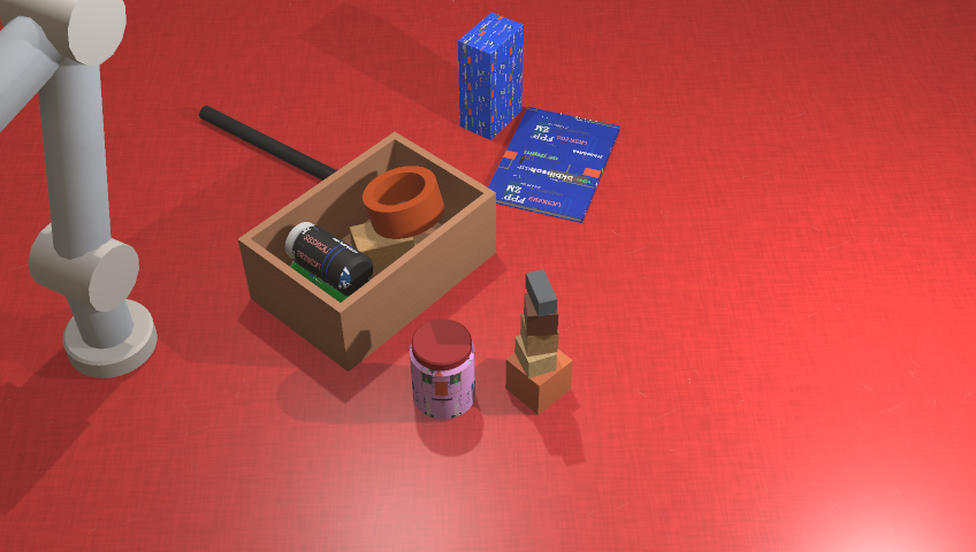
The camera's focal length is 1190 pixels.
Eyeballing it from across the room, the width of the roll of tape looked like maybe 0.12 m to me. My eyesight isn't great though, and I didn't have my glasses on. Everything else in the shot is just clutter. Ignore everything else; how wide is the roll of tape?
Around 0.1 m
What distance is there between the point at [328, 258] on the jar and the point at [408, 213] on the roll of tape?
Around 0.13 m
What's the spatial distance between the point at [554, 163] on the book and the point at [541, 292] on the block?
Around 0.48 m
